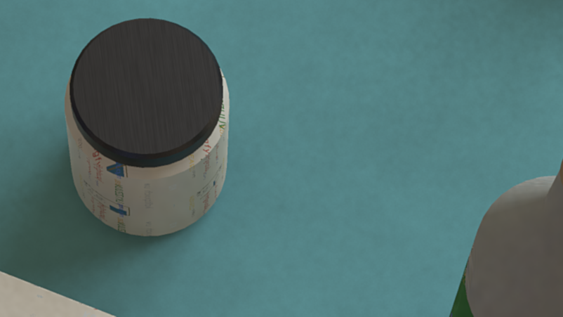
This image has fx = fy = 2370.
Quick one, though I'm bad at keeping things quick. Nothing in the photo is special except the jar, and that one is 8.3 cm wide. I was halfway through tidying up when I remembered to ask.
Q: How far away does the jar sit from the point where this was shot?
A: Depth: 120.2 cm.
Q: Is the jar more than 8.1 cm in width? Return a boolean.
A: True
